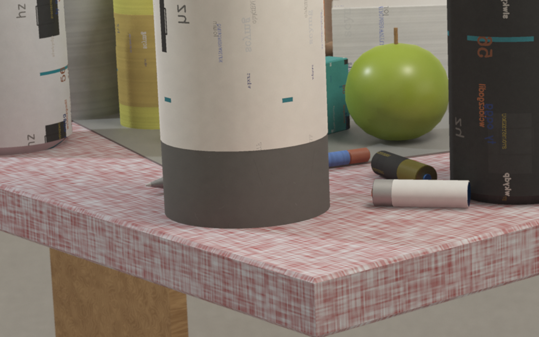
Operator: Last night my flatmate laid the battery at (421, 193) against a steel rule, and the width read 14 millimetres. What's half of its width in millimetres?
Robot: 7
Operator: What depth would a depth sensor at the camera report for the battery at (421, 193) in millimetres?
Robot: 874
